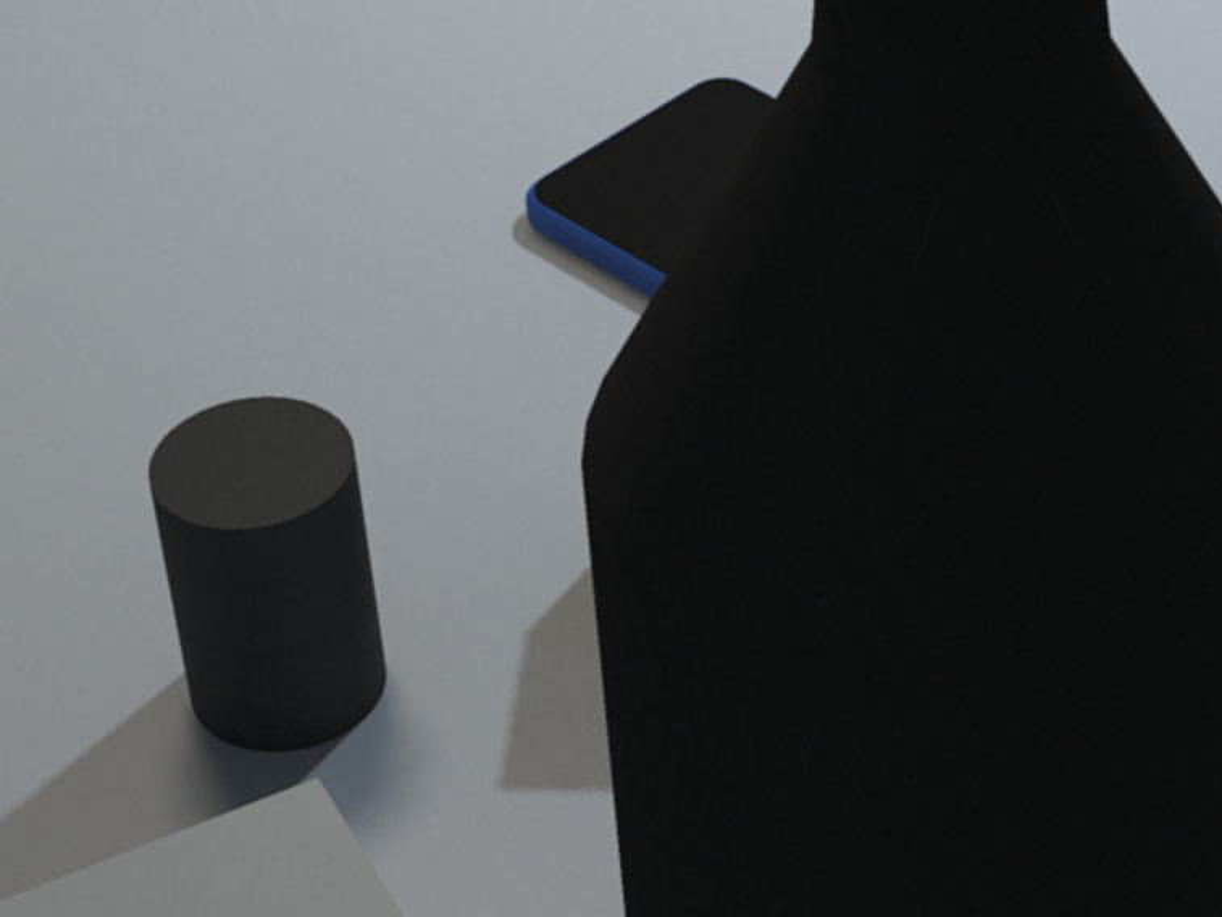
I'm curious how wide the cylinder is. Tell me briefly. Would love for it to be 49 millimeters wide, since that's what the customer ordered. 37 millimeters wide.
